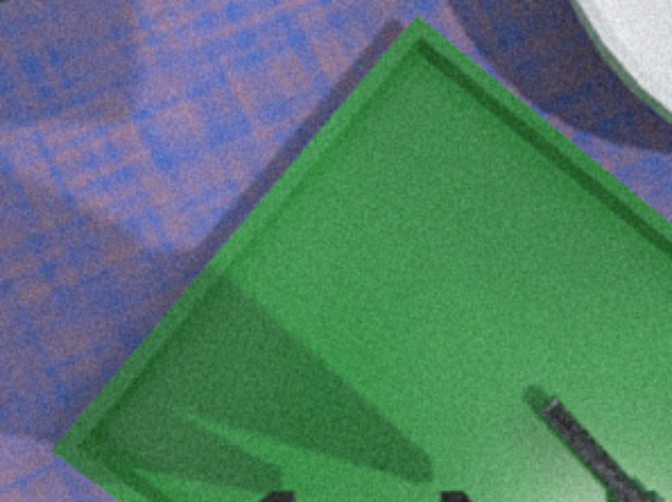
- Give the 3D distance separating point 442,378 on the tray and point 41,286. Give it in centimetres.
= 9.8
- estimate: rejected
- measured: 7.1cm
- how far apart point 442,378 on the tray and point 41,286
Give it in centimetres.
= 7.1
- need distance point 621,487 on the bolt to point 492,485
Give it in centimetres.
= 2.2
